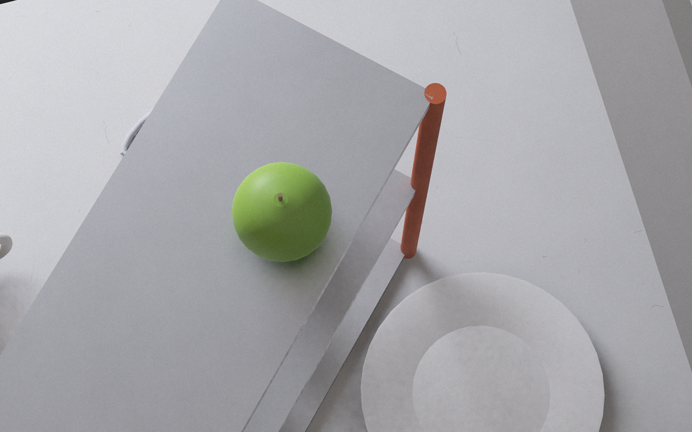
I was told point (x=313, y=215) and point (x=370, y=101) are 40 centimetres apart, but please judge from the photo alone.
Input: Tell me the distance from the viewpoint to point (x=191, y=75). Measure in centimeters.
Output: 107.7 centimetres
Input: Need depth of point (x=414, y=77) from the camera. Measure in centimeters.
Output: 151.9 centimetres
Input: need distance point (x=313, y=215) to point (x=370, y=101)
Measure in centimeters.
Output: 10.7 centimetres
